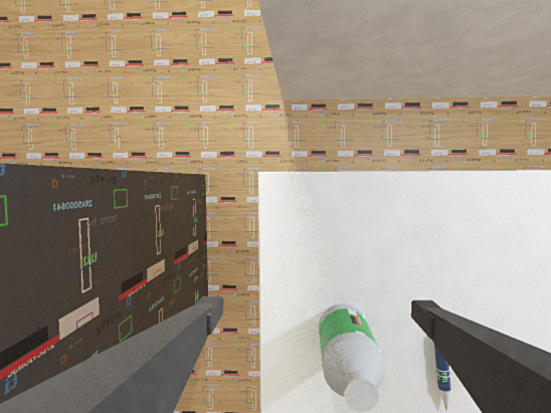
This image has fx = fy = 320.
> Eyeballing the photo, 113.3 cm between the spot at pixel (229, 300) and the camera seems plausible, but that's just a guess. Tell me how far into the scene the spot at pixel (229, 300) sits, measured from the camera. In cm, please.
about 113.1 cm
